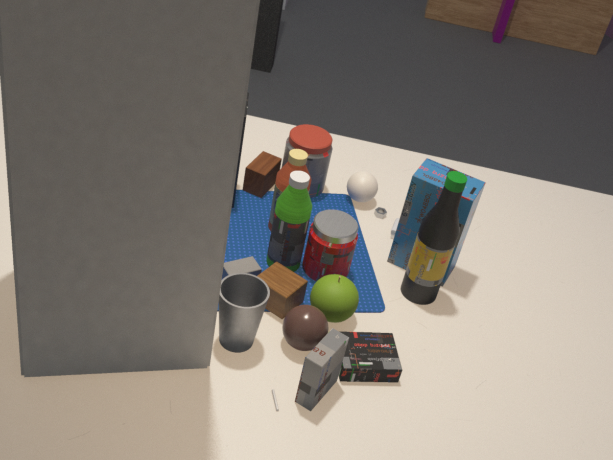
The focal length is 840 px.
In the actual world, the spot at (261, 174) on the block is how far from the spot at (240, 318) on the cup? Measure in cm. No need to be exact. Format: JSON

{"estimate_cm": 38}

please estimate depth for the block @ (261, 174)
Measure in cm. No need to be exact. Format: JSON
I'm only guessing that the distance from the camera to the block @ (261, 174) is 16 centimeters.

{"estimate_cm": 146}

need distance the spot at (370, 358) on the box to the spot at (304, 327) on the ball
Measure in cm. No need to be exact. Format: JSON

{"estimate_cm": 11}

